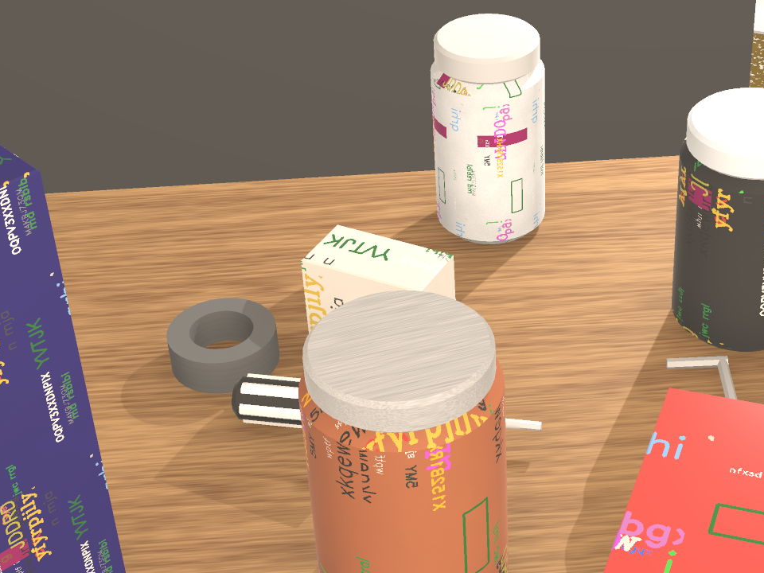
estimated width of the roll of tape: 53 millimeters
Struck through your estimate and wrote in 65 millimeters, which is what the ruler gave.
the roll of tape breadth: 65 millimeters
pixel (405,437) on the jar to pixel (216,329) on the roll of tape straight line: 311 millimeters
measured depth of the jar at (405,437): 739 millimeters
